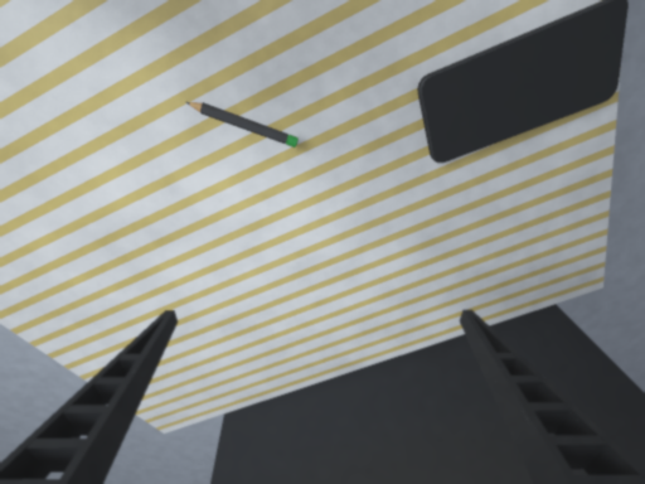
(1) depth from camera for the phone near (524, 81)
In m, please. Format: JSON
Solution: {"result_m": 0.25}
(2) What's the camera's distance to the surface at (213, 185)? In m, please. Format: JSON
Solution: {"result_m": 0.29}
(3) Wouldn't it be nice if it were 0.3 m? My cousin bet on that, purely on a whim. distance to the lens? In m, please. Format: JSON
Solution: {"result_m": 0.29}
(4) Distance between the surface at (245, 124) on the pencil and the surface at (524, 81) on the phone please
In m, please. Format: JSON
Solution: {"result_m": 0.23}
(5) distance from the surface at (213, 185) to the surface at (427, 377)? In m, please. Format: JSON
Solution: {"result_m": 0.49}
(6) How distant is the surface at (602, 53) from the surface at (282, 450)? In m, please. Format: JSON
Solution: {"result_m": 0.68}
